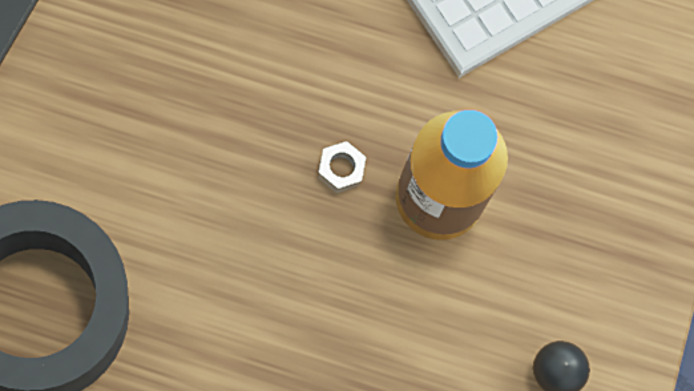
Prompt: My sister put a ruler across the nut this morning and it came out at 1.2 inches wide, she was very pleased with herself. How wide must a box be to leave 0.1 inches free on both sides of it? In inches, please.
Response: It works out to 1.4 inches.

